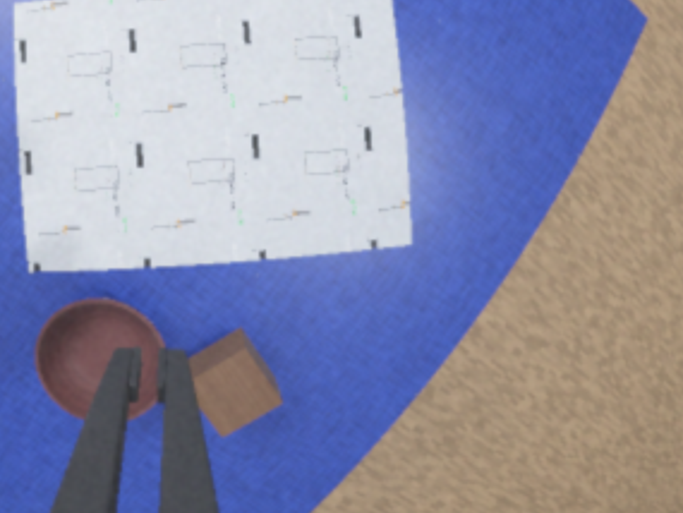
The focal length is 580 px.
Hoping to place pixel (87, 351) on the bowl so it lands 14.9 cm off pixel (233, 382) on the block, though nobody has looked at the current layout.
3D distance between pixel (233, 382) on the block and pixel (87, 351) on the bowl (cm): 12
